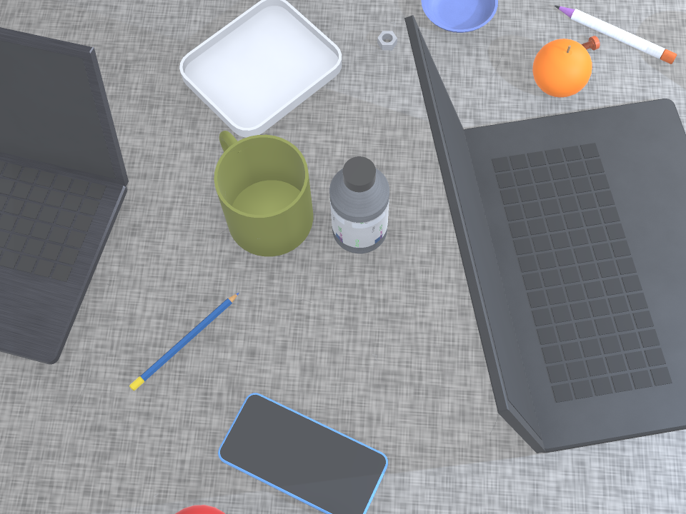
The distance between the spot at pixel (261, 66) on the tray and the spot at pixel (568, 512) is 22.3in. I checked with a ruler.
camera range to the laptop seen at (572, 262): 34.8in
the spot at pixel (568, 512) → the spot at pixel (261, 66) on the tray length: 22.3in
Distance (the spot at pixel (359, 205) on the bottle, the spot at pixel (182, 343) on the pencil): 8.7in
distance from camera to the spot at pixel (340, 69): 39.2in
